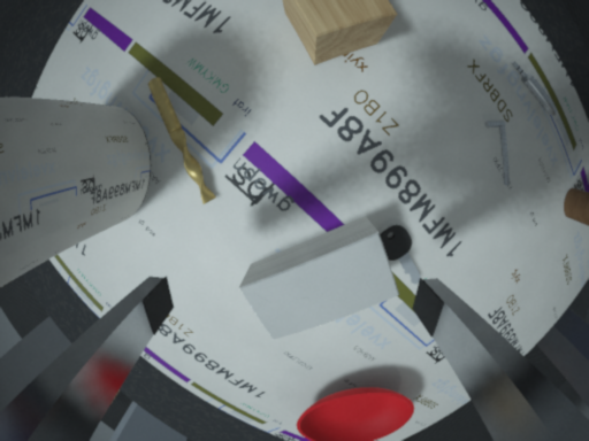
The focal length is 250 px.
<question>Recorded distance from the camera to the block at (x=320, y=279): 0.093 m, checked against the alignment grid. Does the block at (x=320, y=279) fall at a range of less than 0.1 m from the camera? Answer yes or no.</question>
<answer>yes</answer>
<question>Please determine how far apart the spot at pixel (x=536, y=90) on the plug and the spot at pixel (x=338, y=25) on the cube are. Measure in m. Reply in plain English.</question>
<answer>Straight line: 0.119 m.</answer>
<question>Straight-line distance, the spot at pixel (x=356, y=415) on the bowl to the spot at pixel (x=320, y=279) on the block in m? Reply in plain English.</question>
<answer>0.144 m</answer>
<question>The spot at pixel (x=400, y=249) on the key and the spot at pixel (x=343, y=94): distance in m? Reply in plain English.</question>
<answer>0.074 m</answer>
